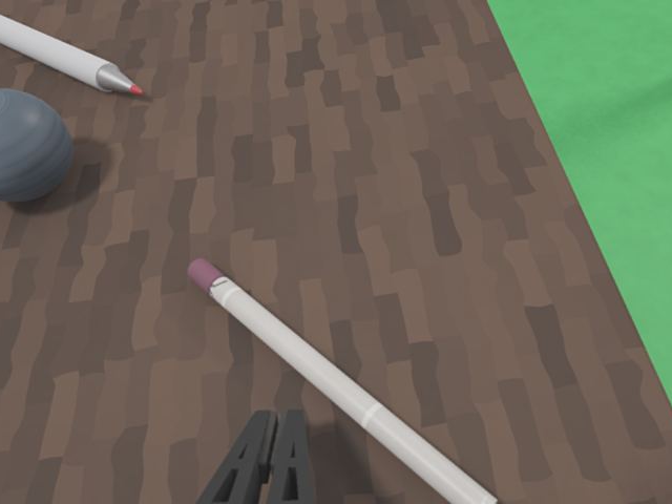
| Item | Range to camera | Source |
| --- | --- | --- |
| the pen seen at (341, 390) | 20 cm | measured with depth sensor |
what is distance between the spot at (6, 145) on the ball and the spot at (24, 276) 5.8 cm
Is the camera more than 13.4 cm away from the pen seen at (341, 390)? Yes
